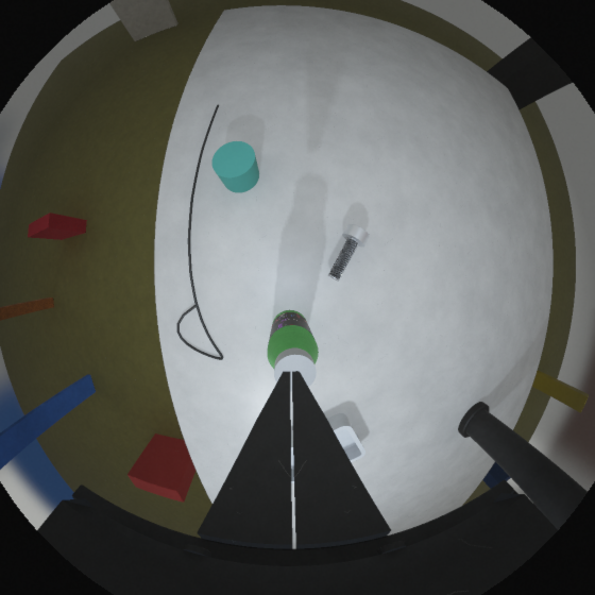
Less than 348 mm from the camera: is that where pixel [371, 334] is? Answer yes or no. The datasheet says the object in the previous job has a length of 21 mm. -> Yes
